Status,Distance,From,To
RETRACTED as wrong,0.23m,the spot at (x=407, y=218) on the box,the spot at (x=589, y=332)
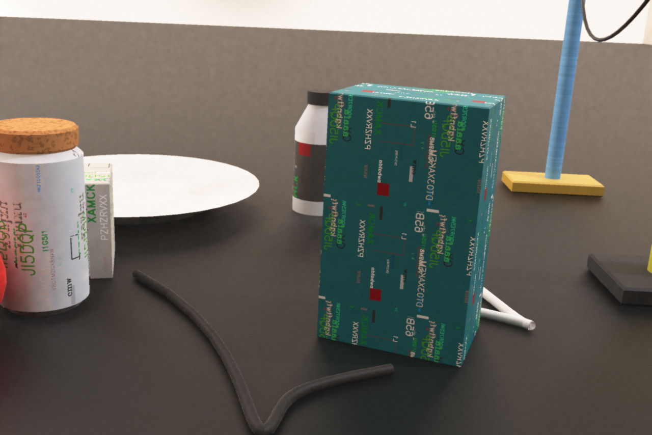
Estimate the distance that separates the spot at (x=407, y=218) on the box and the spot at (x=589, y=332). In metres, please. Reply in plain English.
About 0.176m.
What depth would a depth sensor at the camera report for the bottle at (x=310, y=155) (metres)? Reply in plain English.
0.758m from the camera.
